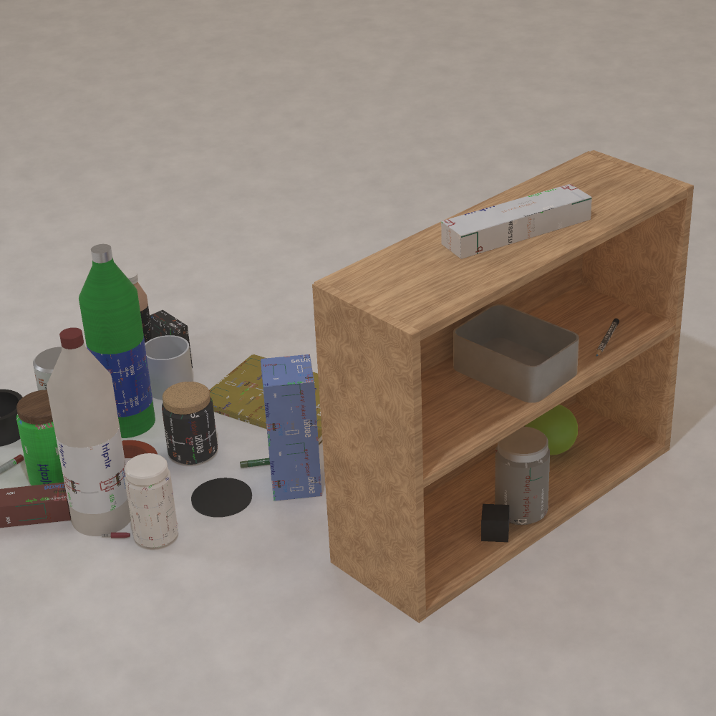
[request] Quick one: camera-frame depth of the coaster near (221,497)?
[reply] 2.1 m
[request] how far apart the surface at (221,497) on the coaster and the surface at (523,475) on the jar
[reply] 0.45 m
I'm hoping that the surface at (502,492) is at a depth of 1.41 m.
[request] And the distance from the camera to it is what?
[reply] 1.99 m
